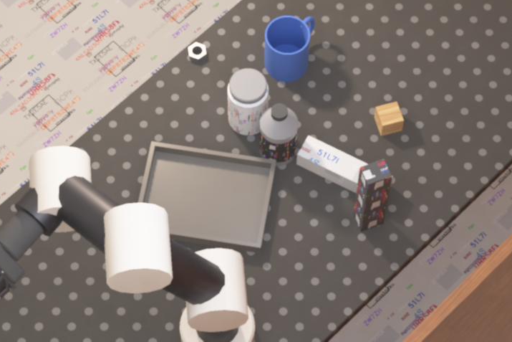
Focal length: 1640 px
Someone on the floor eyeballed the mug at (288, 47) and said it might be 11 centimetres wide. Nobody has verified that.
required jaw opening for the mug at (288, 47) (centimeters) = 8
